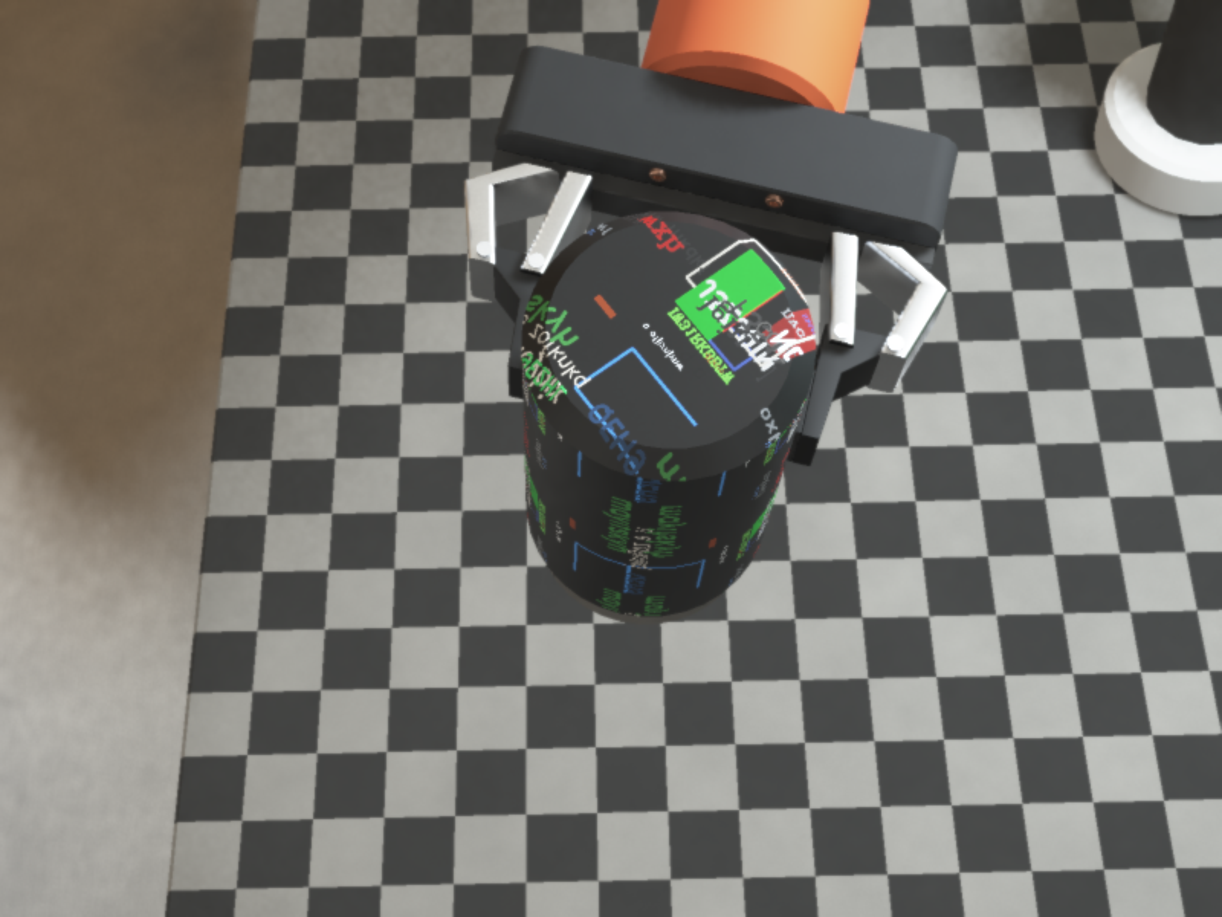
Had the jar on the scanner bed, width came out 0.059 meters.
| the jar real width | 0.059 meters |
